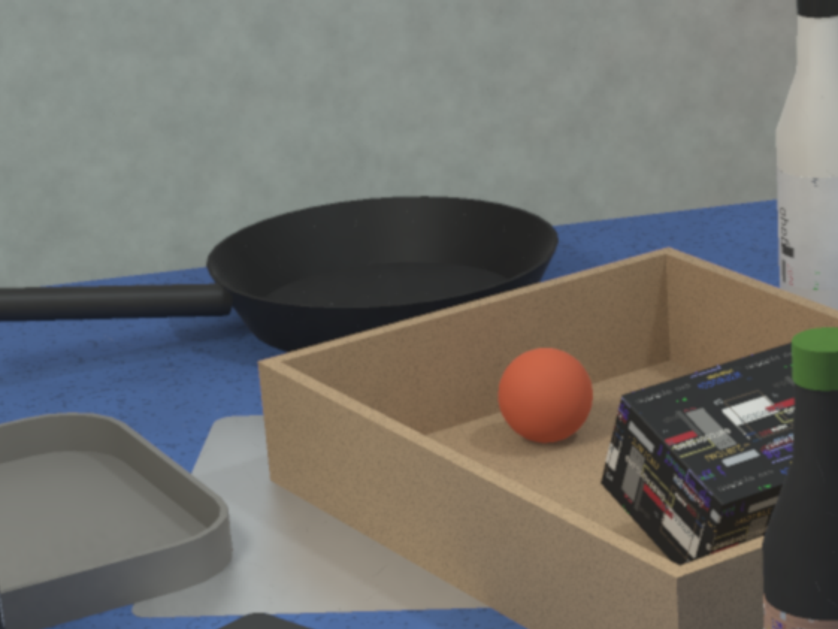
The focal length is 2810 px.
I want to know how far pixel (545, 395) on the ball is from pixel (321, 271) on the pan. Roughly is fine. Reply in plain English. I get 16 in.
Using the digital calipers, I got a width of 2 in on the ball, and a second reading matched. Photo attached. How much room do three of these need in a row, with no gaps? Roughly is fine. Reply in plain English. That would be 6 in.
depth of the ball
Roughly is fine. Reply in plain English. It's 59 in away.
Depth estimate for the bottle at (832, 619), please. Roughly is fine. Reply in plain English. It's 43 in away.
